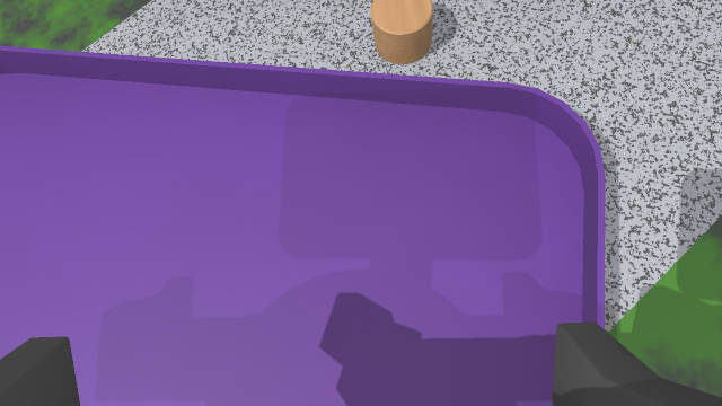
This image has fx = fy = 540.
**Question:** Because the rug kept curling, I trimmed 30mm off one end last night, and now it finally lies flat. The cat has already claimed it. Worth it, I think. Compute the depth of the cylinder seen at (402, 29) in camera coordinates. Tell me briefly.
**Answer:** 208mm from the camera.

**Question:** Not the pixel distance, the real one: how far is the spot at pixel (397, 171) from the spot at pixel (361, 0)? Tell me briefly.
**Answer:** approx 87mm

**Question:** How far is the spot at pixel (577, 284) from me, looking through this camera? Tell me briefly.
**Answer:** 184mm from the camera.

